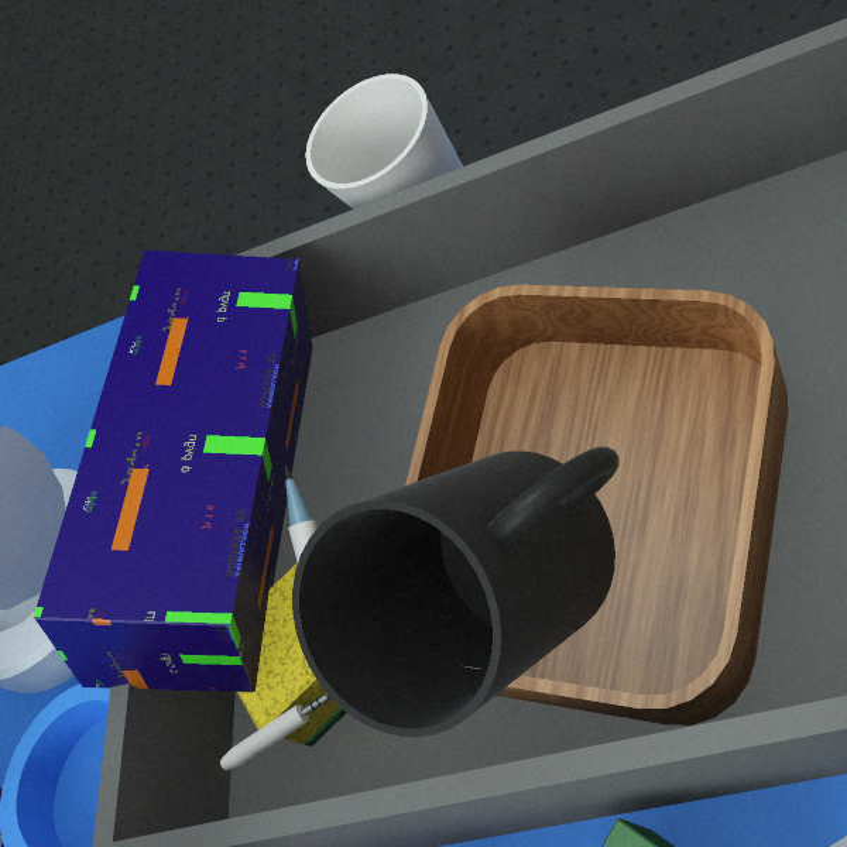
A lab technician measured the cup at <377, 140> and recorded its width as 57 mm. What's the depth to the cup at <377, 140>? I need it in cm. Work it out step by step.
True span ≈ 5.7 cm (given)
Edges: (310, 174), (434, 113)
Apparent span = √((434 - 310)² + (174 - 113)²) = 138 px
Focal length ≈ 1090 px
Depth = focal length · true span / apparent span = 1090 · 5.7 / 138 = 45.0 cm
